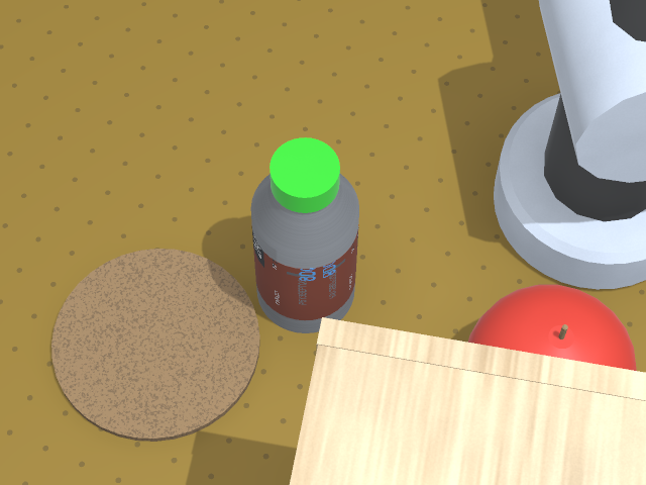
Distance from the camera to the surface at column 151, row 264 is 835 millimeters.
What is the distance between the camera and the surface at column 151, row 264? 835 millimeters
